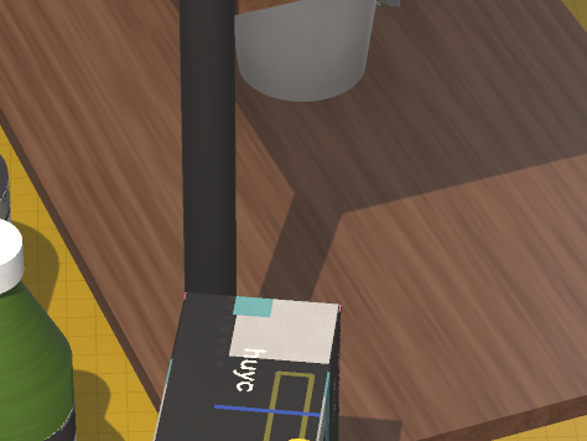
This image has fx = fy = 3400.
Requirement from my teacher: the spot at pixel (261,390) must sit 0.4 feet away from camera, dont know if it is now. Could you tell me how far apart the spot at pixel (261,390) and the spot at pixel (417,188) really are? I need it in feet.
That's roughly 1.1 feet.
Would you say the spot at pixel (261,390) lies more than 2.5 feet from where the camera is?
Yes
